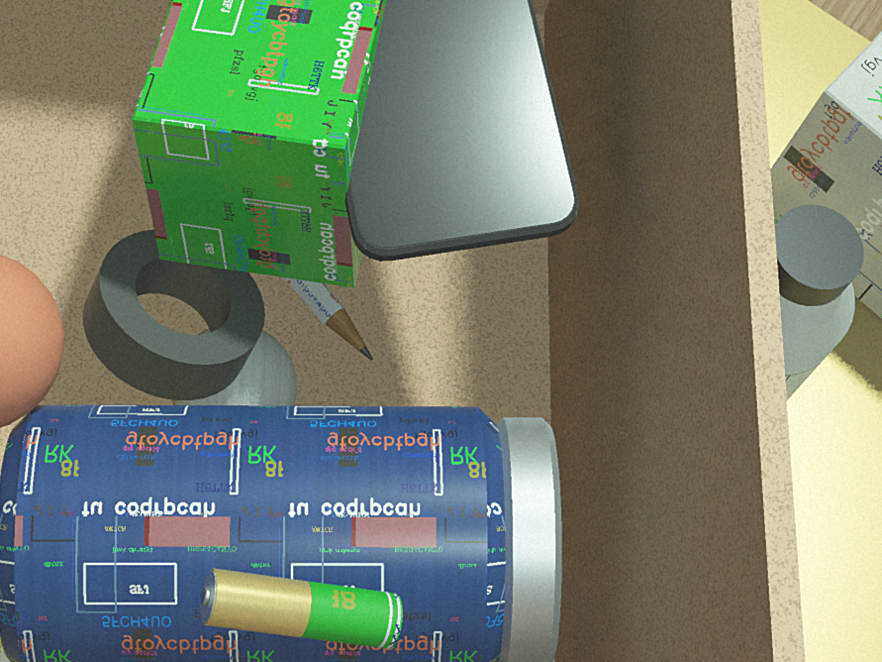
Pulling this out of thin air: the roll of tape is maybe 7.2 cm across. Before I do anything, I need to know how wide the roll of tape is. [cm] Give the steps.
Distance from the camera ≈ 64.3 cm
Edges: (92, 286), (249, 356)
Size in the image = √((249 - 92)² + (356 - 286)²) = 172 px
Focal length ≈ 2040 px
Physical size = distance from the camera · size in the image / focal length = 64.3 · 172 / 2040 = 5.4 cm
